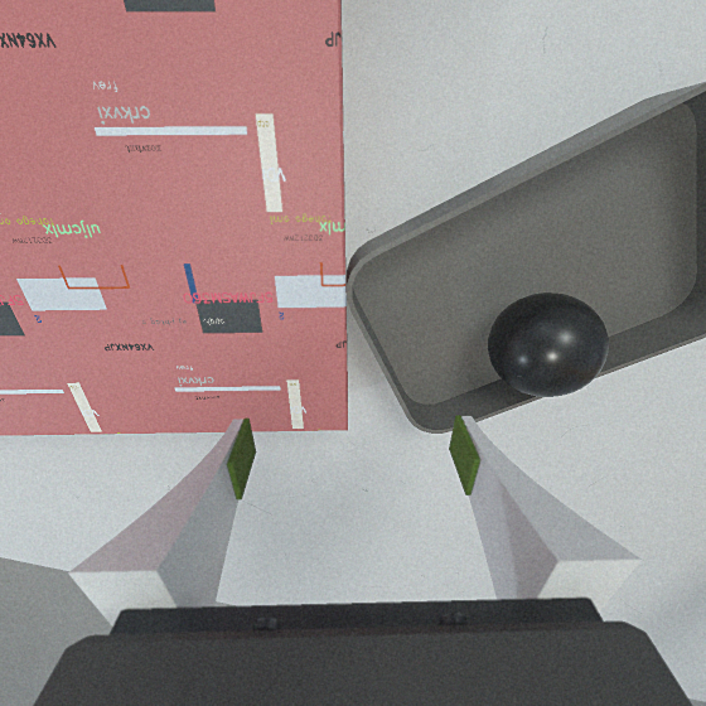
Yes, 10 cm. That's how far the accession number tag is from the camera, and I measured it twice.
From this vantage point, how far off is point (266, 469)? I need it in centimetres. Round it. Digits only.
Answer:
20
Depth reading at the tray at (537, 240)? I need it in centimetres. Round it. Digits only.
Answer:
14
